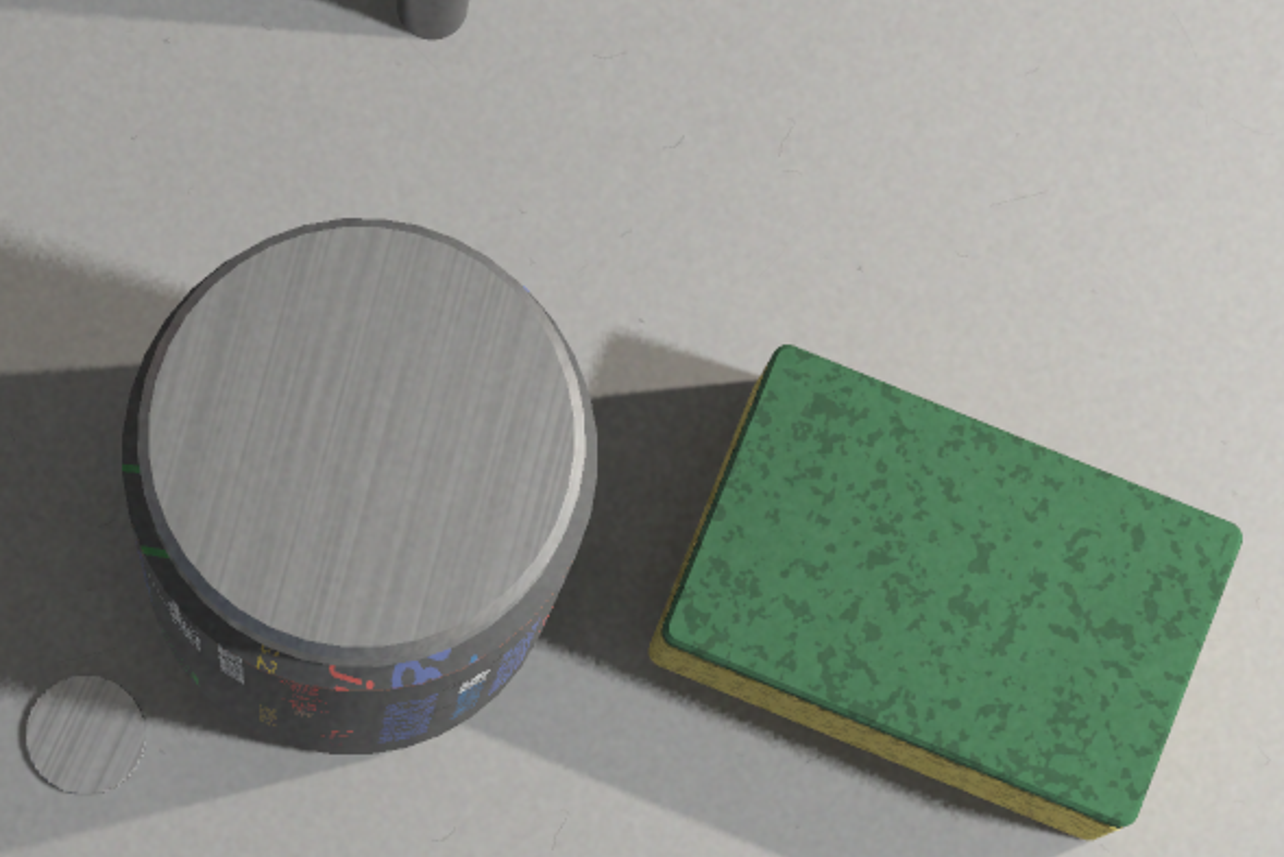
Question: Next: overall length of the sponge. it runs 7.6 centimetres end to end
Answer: 7.6 centimetres

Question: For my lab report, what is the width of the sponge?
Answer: 5.2 centimetres

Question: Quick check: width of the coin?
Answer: 1.8 centimetres

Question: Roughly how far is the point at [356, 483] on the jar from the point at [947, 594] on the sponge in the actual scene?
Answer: 12 centimetres

